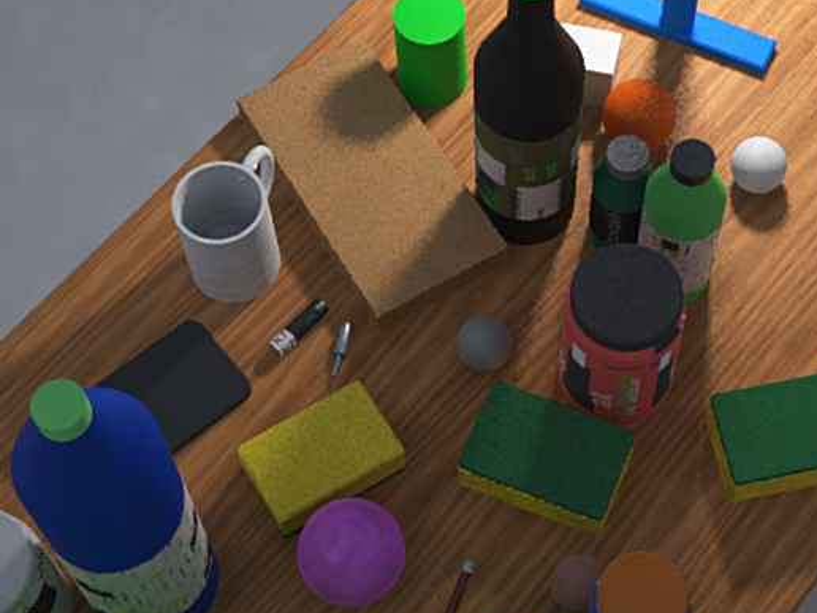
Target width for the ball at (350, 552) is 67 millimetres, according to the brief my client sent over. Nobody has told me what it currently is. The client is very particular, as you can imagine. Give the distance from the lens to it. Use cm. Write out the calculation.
Physical size ≈ 7.0 cm
Edges: (298, 552), (404, 552)
Size in the image = 404 − 298 = 106 px
Focal length ≈ 1810 px
Depth = focal length × physical size / size in the image = 1810 × 7.0 / 106 = 119.5 cm
